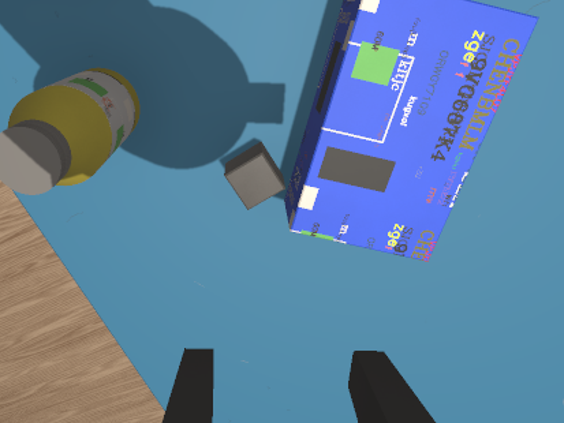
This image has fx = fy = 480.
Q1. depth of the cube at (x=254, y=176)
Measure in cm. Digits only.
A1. 29.6

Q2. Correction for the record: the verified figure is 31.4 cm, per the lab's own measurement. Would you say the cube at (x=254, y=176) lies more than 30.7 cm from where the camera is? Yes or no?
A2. yes

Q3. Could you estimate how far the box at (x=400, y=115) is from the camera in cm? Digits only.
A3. 28

